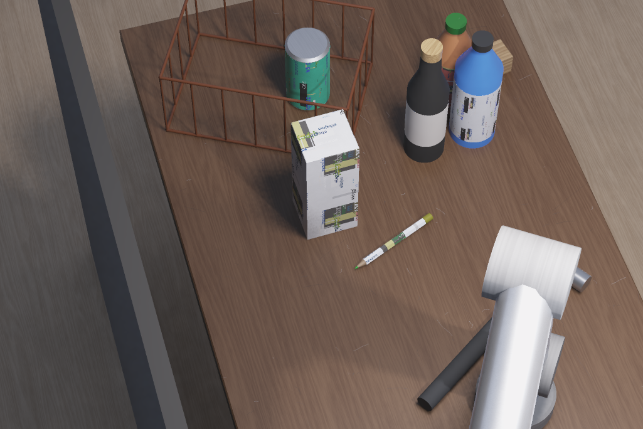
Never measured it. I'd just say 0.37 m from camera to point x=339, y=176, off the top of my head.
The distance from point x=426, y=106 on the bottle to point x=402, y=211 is 0.16 m.
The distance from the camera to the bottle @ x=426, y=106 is 2.36 m.
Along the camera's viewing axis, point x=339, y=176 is 2.29 m out.
